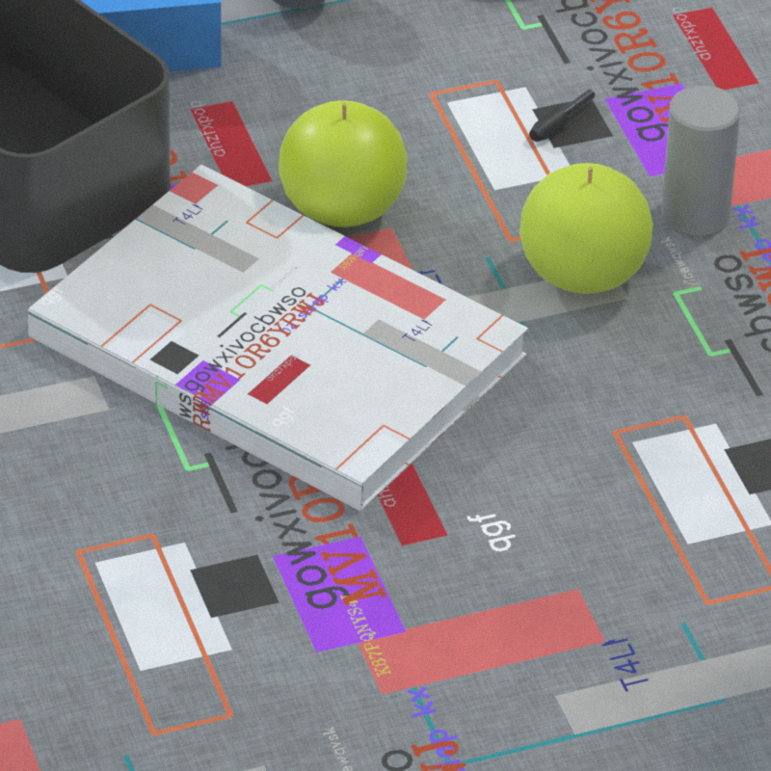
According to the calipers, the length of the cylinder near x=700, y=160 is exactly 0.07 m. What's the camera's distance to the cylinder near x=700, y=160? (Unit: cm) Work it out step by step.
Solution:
Physical span ~ 7.0 cm (as stated)
Endpoints: (694, 234), (706, 86)
Apparent span = sqrt((706 - 694)**2 + (234 - 86)**2) = 148 px
Focal length ~ 4740 px
Depth = focal length * physical span / apparent span = 4740 * 7.0 / 148 = 224.2 cm
